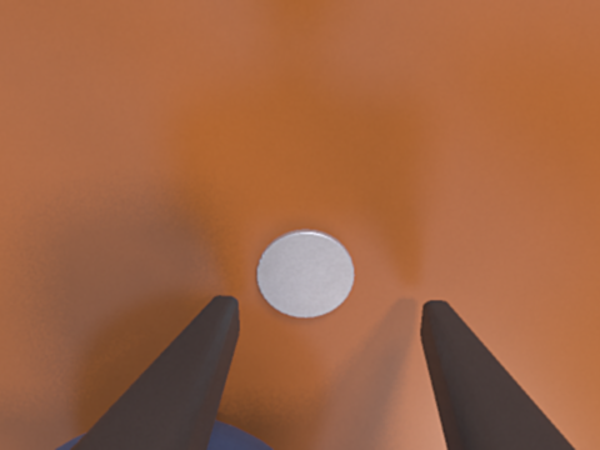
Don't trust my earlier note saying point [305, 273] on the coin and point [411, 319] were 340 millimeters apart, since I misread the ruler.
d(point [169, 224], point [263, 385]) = 50 millimeters
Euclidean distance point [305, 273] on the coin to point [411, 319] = 30 millimeters
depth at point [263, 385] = 139 millimeters
